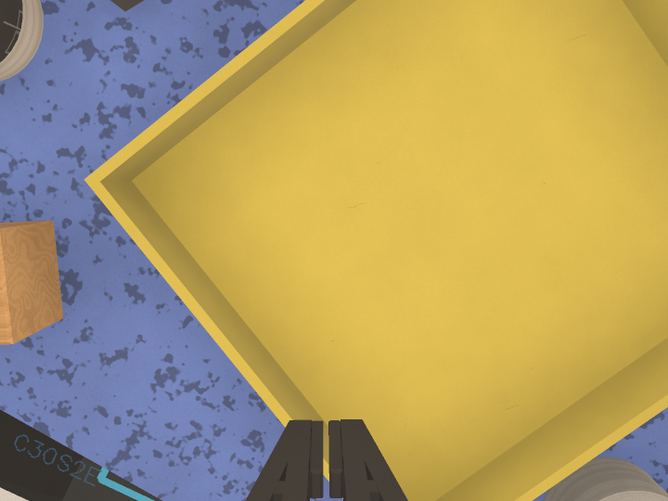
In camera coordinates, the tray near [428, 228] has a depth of 234mm.
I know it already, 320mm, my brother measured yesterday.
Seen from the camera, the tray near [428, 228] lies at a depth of 320mm.
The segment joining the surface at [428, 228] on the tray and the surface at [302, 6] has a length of 128mm.
